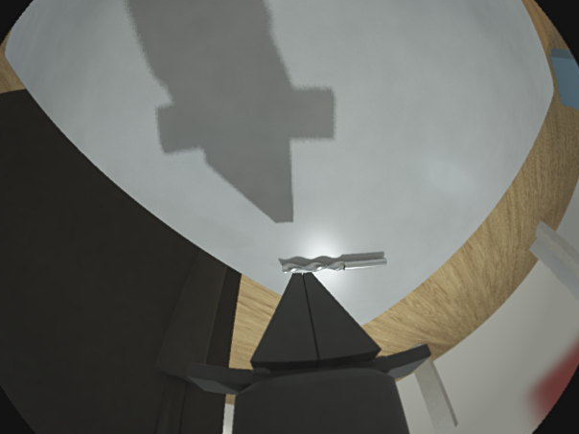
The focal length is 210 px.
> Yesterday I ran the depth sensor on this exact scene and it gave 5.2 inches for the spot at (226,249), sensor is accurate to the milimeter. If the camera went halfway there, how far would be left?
2.6 inches
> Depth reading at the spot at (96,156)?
approximately 3.6 inches
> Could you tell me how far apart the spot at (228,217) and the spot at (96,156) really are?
approximately 4.2 inches
